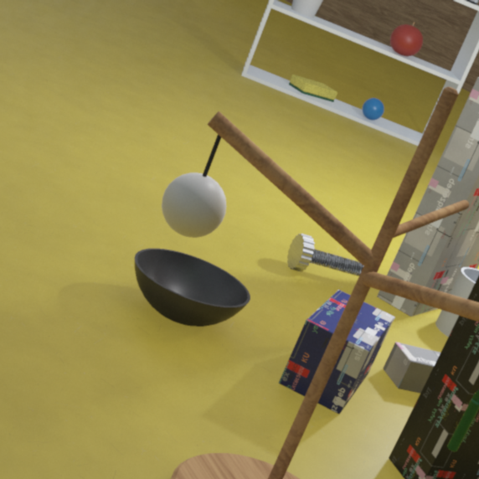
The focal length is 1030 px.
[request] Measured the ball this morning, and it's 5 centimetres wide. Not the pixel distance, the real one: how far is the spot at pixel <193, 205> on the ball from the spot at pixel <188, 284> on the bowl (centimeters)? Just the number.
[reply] 55
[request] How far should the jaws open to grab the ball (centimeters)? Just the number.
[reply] 5
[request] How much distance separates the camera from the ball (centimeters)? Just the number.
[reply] 80
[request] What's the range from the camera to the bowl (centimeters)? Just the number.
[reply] 135
